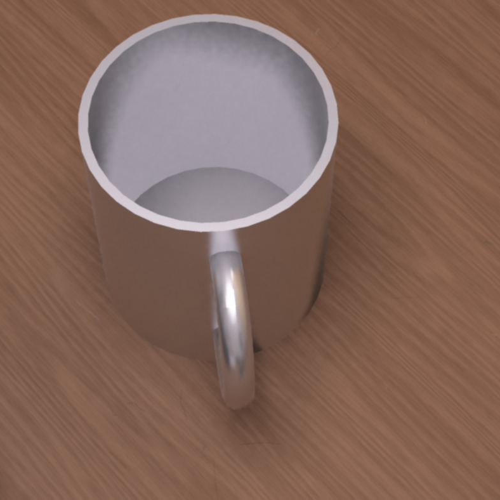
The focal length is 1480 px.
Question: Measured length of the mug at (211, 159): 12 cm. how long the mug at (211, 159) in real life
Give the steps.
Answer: True size = 12.0 cm (from the question)
Answer: 12.0 cm
